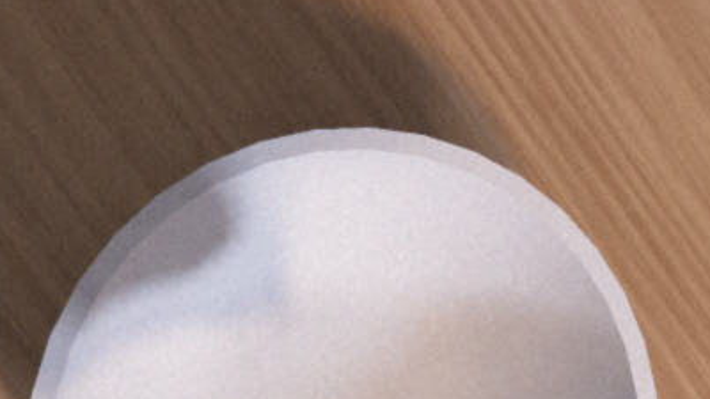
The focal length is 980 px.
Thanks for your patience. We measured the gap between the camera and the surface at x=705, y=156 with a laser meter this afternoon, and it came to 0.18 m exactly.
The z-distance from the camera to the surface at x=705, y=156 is 0.18 m.
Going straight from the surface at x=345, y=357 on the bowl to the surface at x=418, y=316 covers 0.014 m.
